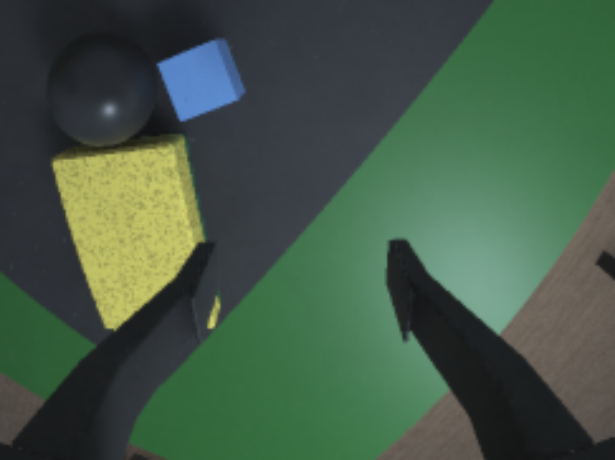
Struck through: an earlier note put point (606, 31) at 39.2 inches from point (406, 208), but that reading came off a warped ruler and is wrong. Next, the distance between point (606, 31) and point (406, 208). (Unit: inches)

approx. 6.8 inches

